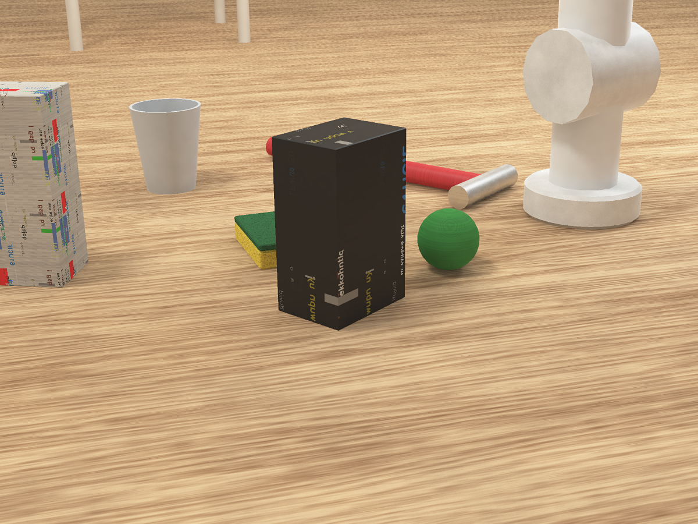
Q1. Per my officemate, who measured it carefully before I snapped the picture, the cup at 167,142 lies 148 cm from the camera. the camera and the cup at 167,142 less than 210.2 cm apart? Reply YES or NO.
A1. YES

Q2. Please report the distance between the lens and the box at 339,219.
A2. 100 cm

